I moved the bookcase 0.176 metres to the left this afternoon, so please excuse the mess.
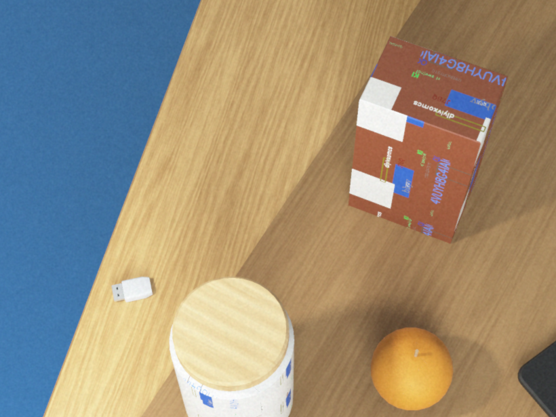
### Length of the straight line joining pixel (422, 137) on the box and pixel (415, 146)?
The straight-line distance between pixel (422, 137) on the box and pixel (415, 146) is 0.016 metres.

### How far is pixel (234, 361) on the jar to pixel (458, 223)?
Going straight from pixel (234, 361) on the jar to pixel (458, 223) covers 0.295 metres.

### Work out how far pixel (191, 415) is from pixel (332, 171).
The vector from pixel (191, 415) to pixel (332, 171) has a length of 0.265 metres.

